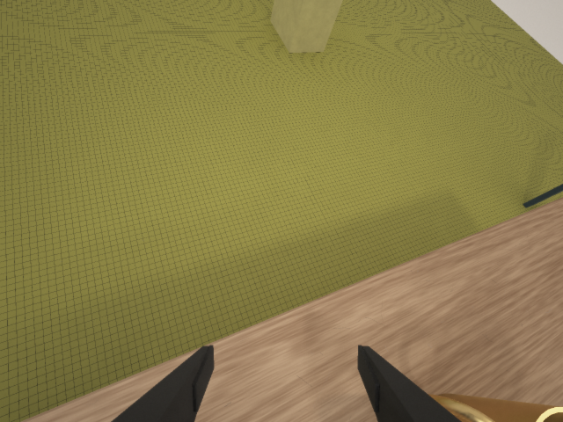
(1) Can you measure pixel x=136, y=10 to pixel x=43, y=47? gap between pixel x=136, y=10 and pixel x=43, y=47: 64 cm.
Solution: 64 cm
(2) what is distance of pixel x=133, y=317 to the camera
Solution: 103.6 cm
